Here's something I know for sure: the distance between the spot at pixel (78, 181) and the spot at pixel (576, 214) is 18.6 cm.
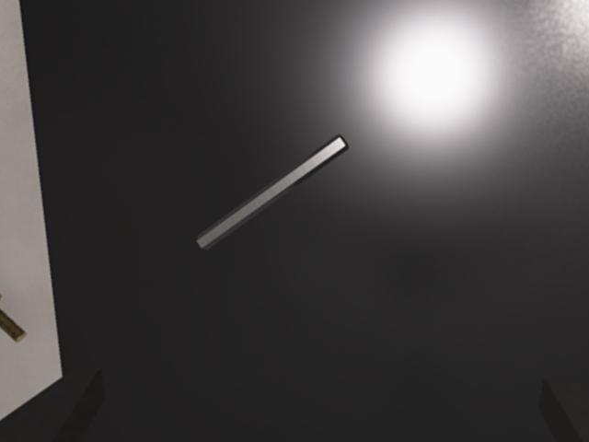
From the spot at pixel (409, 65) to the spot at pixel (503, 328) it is 9.8 cm.
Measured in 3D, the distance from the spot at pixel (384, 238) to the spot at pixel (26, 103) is 15.2 cm.
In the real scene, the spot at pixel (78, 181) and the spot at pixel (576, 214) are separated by 18.6 cm, point to point.
